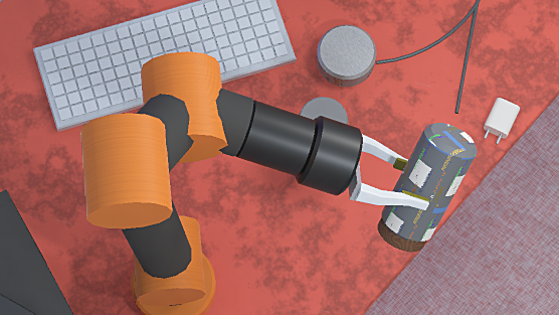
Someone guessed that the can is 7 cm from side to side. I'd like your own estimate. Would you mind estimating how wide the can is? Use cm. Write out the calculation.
Depth ≈ 198.7 cm
Opposite edges: (317, 55), (375, 55)
Apparent size = 375 - 317 = 58 px
Focal length ≈ 1390 px
Real size = depth * apparent size / focal length = 198.7 * 58 / 1390 = 8.3 cm
